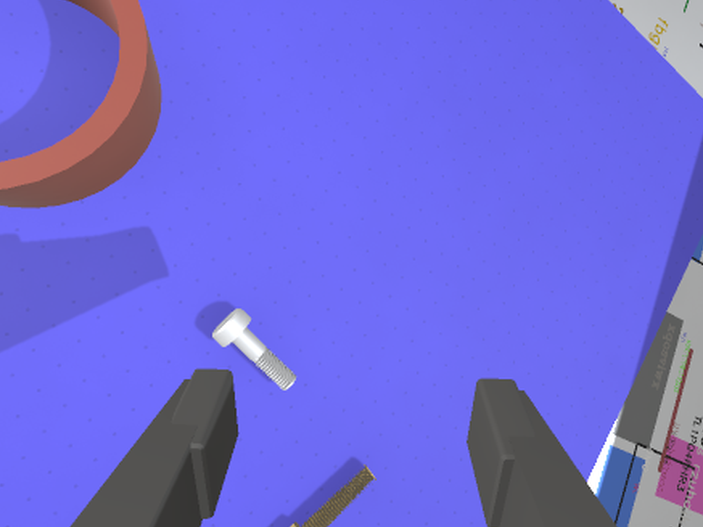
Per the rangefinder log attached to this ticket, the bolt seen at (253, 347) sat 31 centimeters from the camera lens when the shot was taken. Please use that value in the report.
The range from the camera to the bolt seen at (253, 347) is 31 centimeters.
